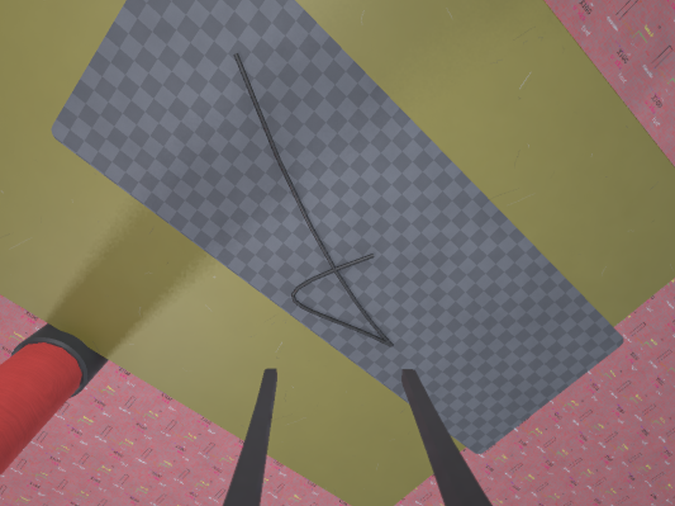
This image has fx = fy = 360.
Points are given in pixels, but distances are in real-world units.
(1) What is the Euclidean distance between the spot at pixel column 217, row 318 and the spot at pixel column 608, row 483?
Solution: 2048 mm
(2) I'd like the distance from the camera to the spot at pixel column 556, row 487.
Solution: 1632 mm
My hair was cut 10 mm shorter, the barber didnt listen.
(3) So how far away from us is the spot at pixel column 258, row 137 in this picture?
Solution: 378 mm
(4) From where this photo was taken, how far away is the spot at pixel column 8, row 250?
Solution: 389 mm
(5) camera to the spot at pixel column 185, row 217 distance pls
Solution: 395 mm
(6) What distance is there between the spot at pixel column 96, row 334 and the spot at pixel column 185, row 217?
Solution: 192 mm
